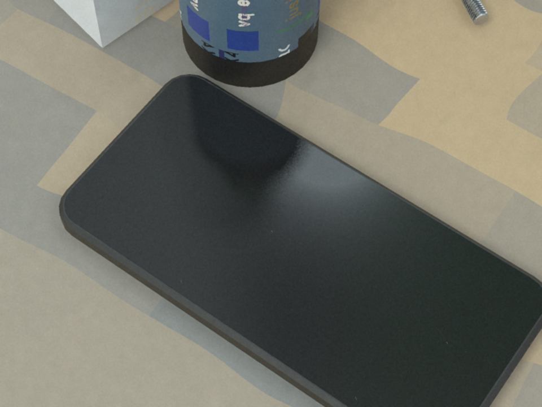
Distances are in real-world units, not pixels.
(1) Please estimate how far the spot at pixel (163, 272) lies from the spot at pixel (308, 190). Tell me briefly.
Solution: About 5.5 cm, straight-line.
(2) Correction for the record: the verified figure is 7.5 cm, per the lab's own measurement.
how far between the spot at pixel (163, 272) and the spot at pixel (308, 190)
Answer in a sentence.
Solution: It's 7.5 cm, as stated.
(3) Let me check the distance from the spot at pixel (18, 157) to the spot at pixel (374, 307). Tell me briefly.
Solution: 18.1 cm
